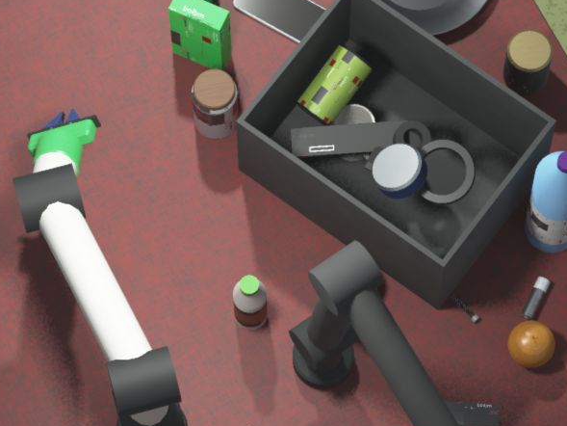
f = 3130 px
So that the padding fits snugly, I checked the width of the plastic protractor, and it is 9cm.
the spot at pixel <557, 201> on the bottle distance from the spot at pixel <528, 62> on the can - 31cm
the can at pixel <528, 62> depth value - 504cm
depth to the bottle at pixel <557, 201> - 482cm
